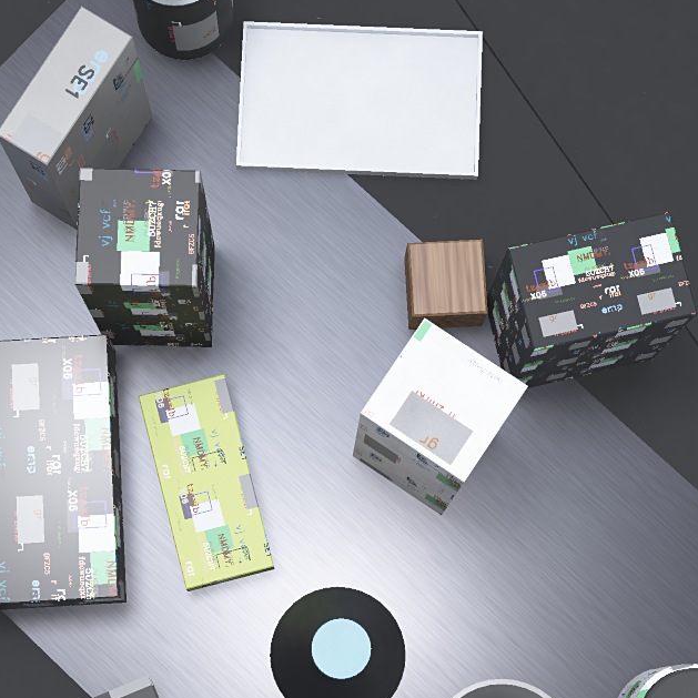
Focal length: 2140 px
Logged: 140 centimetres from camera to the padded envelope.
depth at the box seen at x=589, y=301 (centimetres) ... 126
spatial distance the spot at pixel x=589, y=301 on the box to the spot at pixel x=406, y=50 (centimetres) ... 28
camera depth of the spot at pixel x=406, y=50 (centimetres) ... 145
